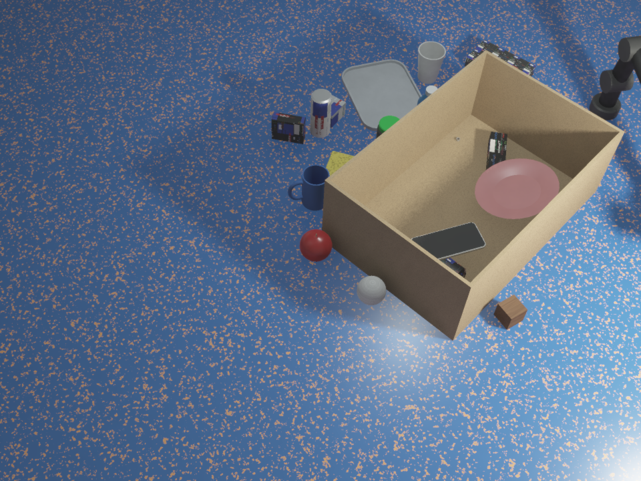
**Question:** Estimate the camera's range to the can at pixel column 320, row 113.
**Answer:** Approximately 6.8 feet.

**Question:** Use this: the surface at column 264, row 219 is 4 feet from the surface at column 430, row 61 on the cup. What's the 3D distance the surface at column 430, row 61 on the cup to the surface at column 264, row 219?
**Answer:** 4 feet.

